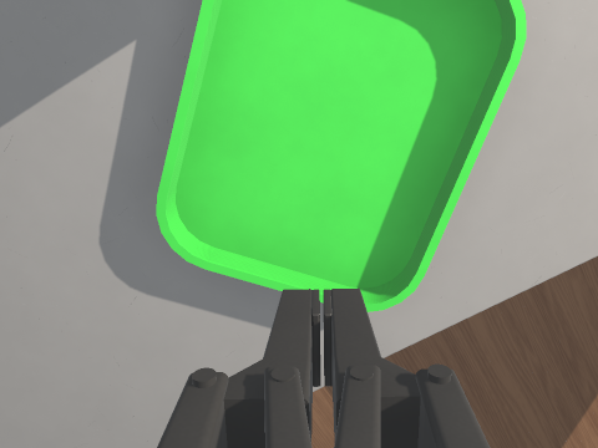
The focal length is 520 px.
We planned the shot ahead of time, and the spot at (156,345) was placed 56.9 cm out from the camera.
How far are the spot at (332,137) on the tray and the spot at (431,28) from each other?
~12.9 cm.
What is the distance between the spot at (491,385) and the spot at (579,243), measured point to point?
~141.1 cm.
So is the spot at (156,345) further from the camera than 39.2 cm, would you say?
Yes.
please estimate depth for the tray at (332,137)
~47.9 cm.
